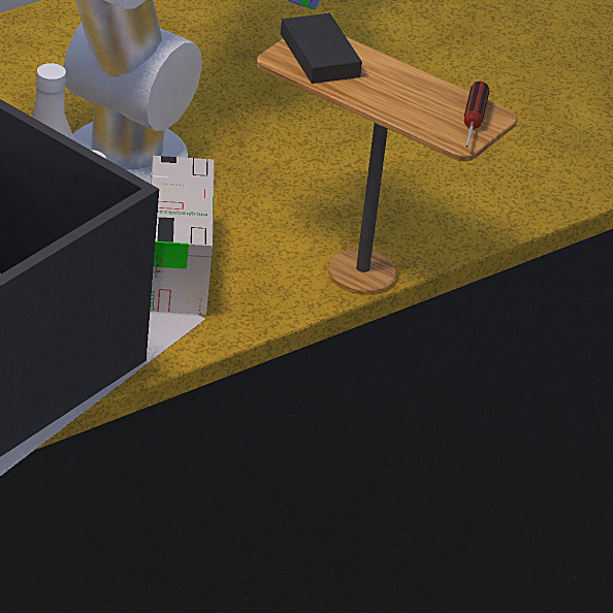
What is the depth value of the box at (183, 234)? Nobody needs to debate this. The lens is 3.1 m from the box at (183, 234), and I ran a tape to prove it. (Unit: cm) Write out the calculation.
Distance from the camera = 310.0 cm (from the question)
So the depth is 310.0 cm.
